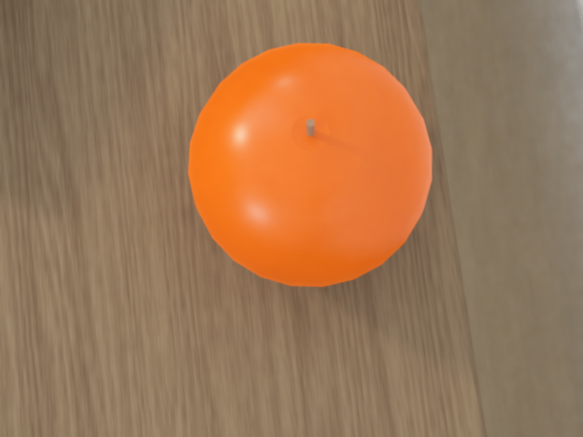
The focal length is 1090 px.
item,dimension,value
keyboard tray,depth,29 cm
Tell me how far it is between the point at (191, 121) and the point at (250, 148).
~8.4 cm

